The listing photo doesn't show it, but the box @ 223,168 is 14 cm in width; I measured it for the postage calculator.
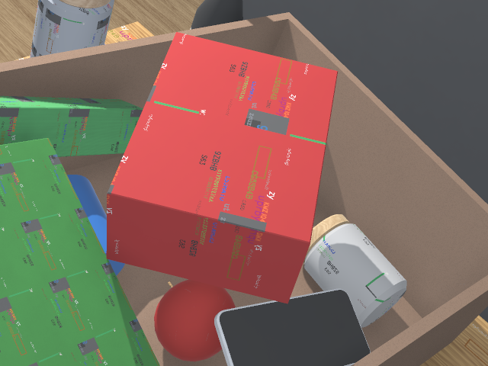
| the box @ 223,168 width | 14 cm. |
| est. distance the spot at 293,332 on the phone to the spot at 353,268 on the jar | 10 cm. |
